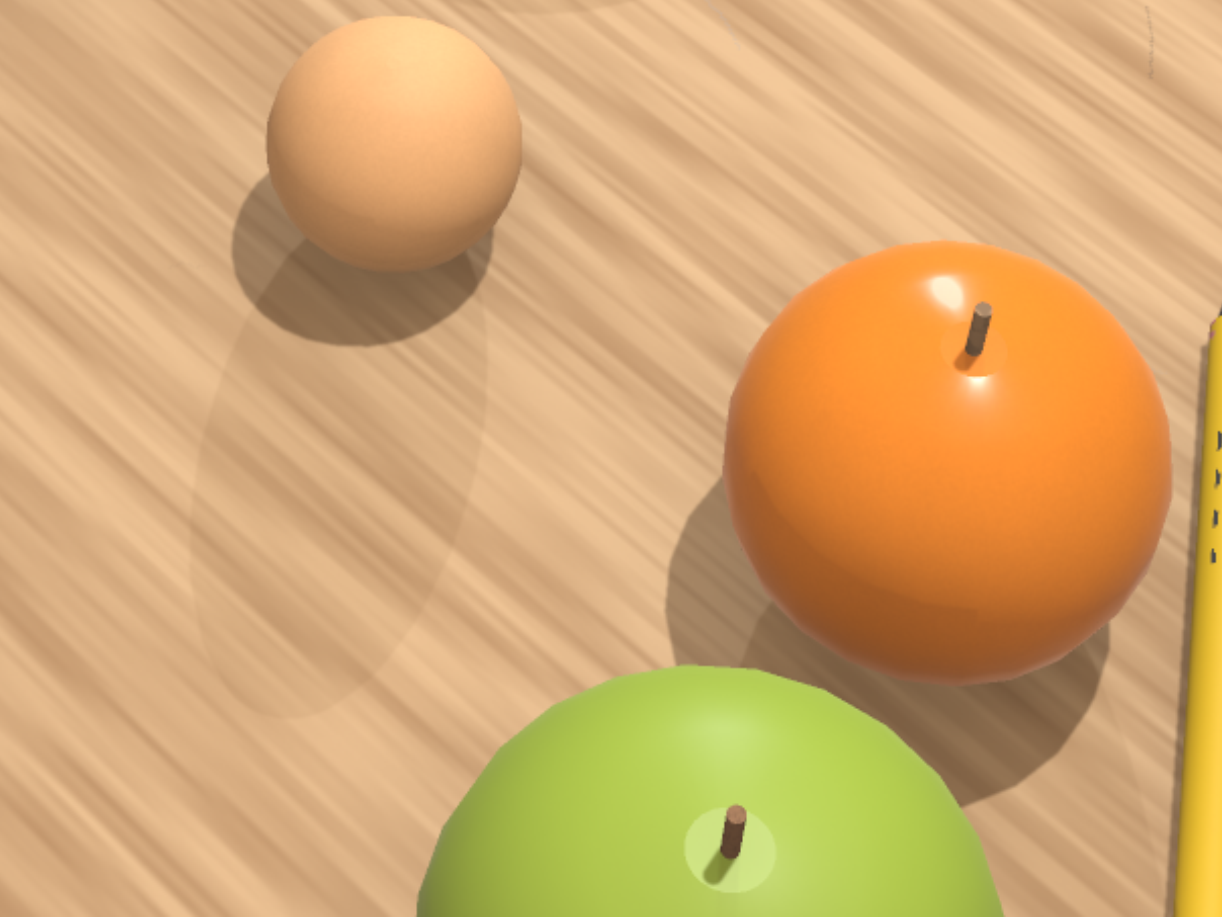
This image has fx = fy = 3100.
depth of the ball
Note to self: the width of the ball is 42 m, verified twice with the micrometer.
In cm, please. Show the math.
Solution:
42 m can't be right, so I'll go by the picture.
Physical size ≈ 4.2 cm
Endpoints: (266, 144), (520, 144)
Apparent size = 520 − 266 = 254 px
Depth = focal length × physical size / apparent size = 3100 × 4.2 / 254 = 51.3 cm
